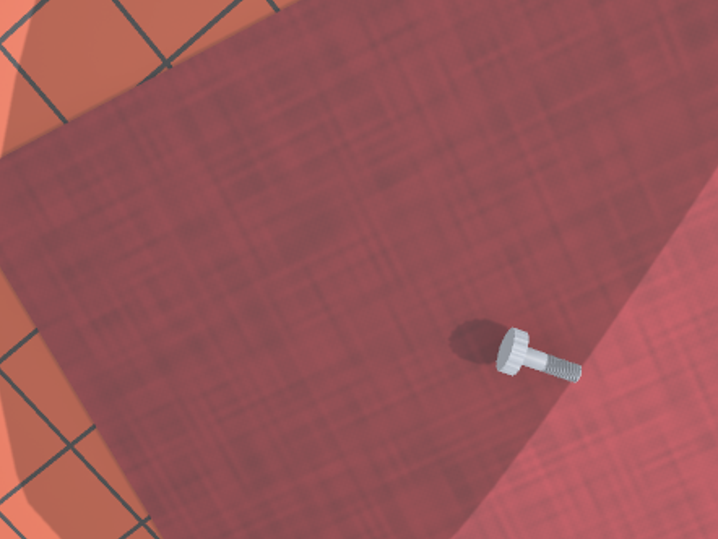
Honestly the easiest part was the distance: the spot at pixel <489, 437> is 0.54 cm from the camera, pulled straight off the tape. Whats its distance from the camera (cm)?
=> It looks closer to 21.7 cm, so I'd double-check that 0.54 cm.
